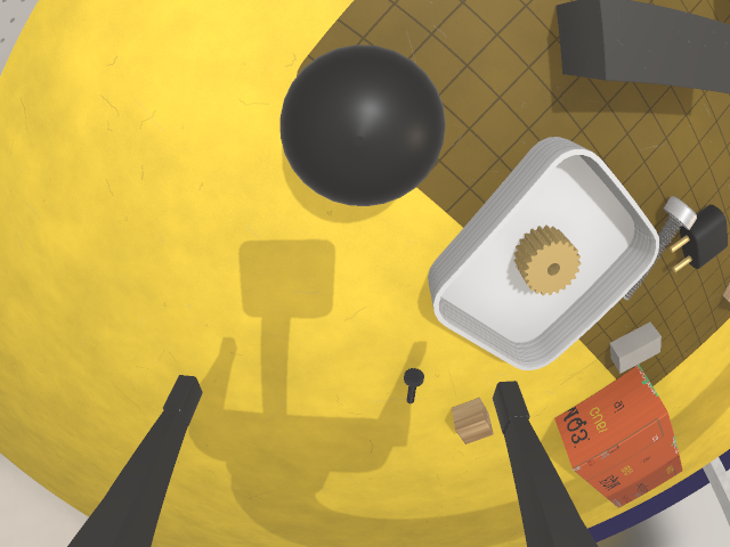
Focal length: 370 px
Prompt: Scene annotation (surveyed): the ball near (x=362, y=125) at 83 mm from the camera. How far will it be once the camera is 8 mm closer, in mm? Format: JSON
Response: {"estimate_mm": 75}

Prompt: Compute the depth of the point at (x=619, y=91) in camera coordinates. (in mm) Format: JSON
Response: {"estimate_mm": 113}

